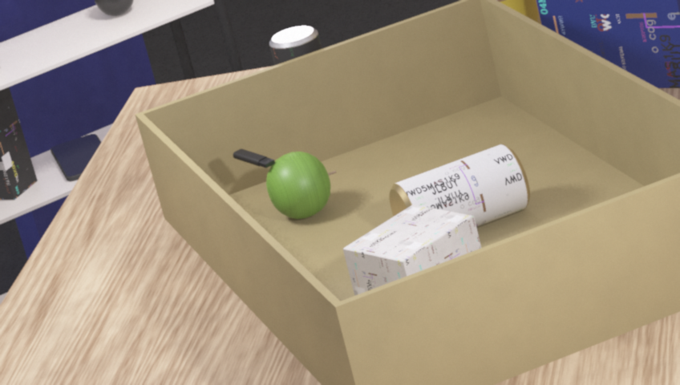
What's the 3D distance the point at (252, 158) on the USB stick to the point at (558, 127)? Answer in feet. 1 ft
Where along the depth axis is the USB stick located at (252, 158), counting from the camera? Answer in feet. 8.1 ft
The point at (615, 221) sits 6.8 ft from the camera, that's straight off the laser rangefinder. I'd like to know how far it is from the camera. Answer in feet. 6.8 ft
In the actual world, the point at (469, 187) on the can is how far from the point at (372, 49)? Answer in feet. 1 ft
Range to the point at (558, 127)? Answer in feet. 8.3 ft
